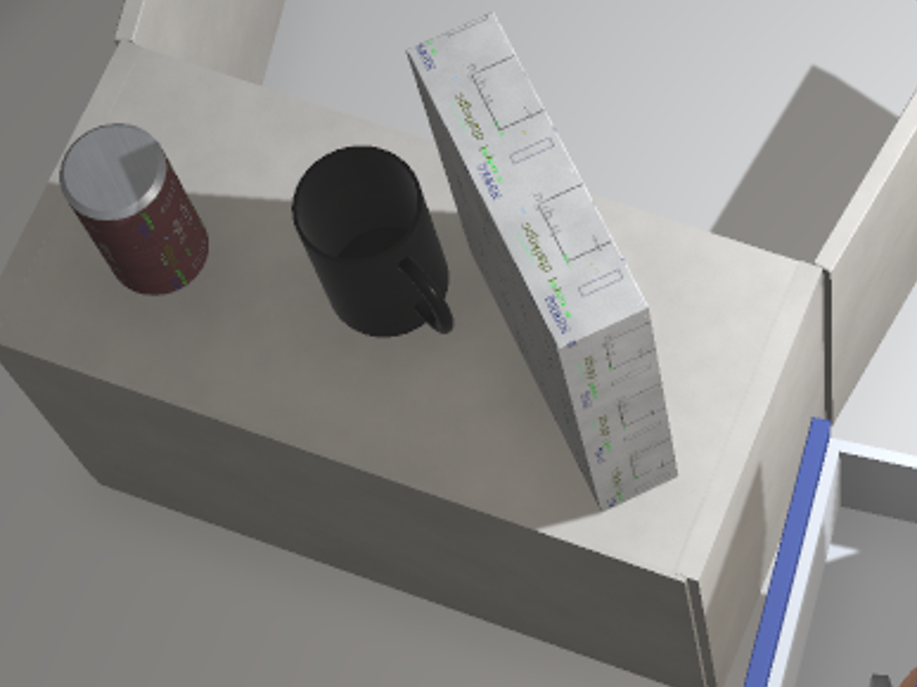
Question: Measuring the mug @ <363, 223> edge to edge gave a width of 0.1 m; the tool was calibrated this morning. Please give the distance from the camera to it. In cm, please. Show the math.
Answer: Real size ≈ 10.0 cm (as stated)
Edge pixels: (313, 267), (432, 227)
Size in pixels = sqrt((432 - 313)^2 + (267 - 227)^2) = 126 px
Focal length ≈ 2580 px
Distance from the camera = focal length * real size / size in pixels = 2580 * 10.0 / 126 = 204.8 cm
